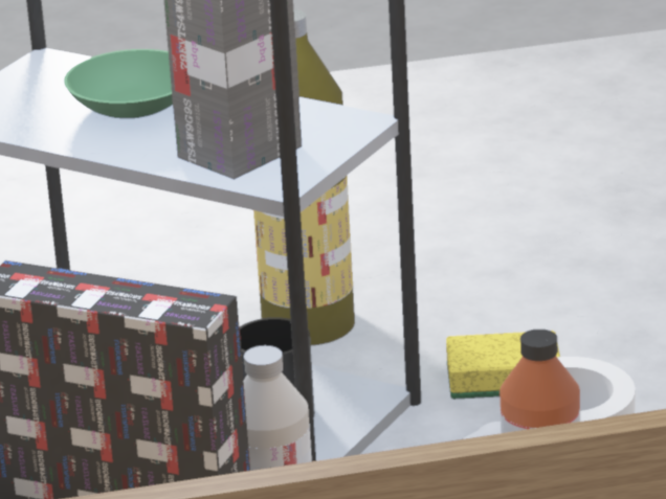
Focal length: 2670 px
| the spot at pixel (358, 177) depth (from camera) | 278 centimetres |
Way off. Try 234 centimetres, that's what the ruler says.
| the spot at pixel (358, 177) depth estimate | 234 centimetres |
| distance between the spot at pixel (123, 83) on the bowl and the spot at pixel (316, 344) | 27 centimetres |
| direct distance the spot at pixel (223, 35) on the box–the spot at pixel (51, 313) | 23 centimetres |
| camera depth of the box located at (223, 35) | 176 centimetres |
